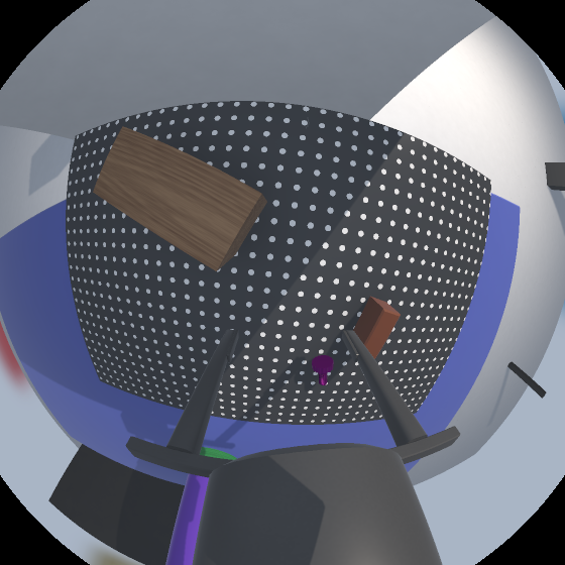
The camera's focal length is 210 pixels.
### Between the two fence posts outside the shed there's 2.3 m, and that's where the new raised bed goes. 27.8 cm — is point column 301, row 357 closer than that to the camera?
Yep.

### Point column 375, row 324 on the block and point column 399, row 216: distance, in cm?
8.7 cm.

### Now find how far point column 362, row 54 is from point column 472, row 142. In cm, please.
116.6 cm.

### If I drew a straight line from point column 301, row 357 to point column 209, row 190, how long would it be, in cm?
15.3 cm.

